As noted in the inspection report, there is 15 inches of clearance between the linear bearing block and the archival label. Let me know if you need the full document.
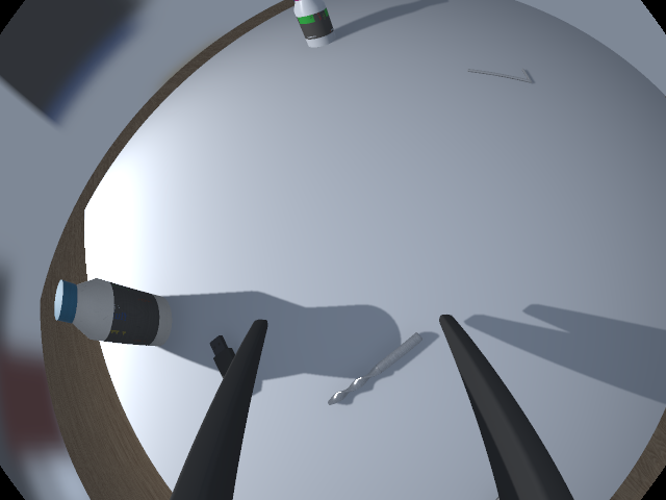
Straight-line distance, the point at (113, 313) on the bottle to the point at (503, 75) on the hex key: 17 inches.
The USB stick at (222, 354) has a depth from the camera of 6 inches.
